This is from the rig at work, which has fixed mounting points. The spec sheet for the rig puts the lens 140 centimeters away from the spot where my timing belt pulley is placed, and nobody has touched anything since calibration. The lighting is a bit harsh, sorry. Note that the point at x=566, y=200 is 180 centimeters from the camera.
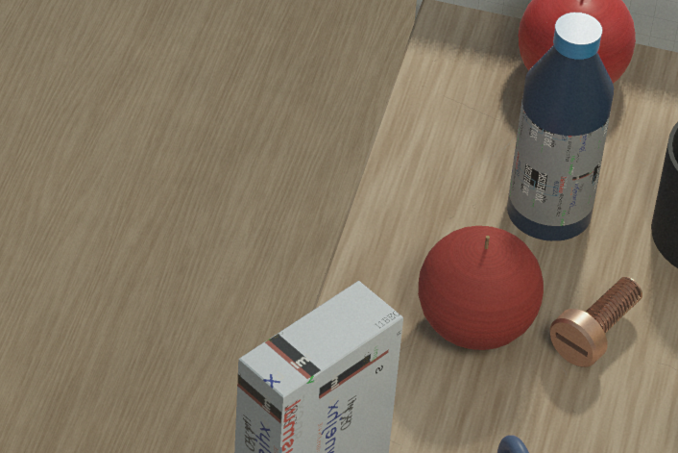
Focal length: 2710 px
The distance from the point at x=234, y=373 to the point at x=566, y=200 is 89 centimeters.
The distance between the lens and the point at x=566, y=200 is 180 centimeters.
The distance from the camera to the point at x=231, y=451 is 257 centimeters.
